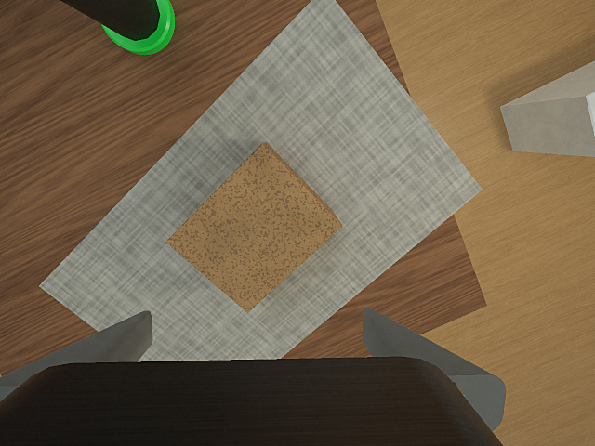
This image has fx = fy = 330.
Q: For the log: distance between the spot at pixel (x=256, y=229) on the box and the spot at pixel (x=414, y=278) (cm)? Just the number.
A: 29.2
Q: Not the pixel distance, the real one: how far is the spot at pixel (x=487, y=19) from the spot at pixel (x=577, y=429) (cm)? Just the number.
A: 226.3
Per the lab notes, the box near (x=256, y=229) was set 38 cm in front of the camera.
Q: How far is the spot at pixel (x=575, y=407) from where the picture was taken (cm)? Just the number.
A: 167.9
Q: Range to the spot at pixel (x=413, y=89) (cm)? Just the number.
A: 124.2
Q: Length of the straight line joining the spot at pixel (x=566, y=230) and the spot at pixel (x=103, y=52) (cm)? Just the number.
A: 175.8
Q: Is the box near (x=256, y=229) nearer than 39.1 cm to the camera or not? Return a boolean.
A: true
